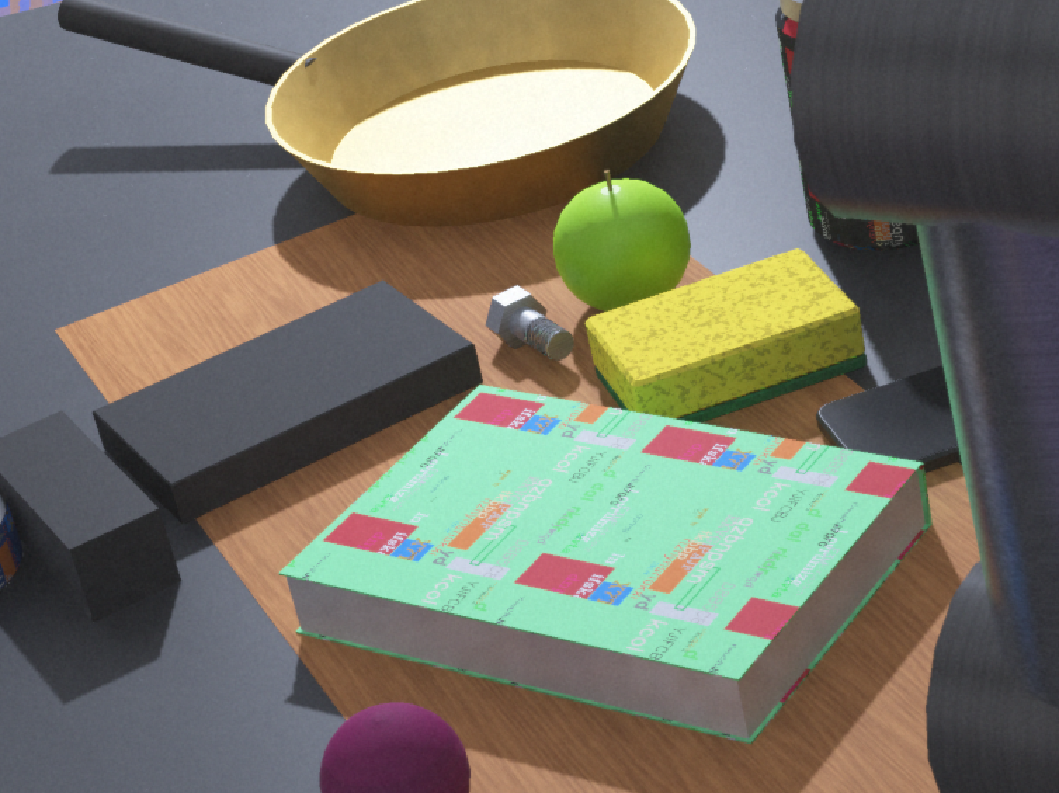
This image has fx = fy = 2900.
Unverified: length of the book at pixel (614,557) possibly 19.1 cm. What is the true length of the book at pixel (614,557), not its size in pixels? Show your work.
Distance ~ 121.0 cm
Opposite edges: (340, 515), (863, 607)
Size in the image = sqrt((863 - 340)**2 + (607 - 515)**2) = 531 px
Real size = distance * size in the image / focal length = 121.0 * 531 / 2900 = 22.2 cm
